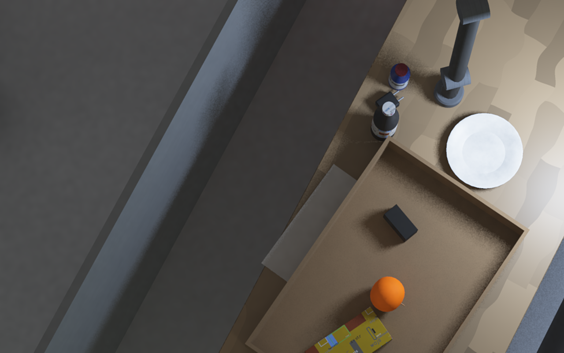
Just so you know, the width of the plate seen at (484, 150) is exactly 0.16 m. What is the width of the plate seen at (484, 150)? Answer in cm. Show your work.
Real span ≈ 16.0 cm (from the question)
No estimate is needed, so the answer is 16.0 cm.
